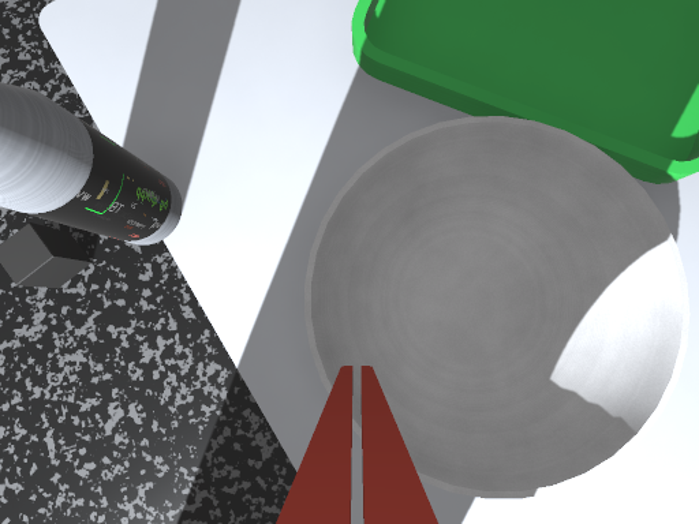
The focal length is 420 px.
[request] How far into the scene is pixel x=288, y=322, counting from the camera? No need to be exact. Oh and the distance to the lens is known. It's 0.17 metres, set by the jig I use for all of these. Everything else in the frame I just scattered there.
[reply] 0.17 metres
